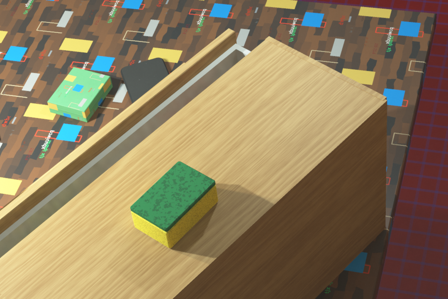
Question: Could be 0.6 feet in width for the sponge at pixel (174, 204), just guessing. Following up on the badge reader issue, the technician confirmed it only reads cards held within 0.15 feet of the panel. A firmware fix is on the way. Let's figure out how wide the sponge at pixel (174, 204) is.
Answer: roughly 0.2 feet

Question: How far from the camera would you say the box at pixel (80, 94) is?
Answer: roughly 5.8 feet

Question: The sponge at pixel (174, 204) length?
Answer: roughly 0.3 feet

